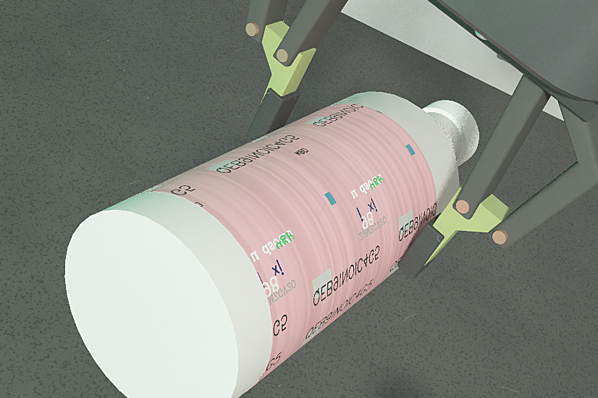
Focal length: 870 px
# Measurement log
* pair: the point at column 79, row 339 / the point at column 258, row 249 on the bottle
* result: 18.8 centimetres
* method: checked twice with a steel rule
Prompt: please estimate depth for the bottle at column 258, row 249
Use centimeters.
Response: 23.7 centimetres

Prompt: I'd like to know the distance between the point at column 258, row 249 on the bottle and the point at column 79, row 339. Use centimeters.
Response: 18.8 centimetres

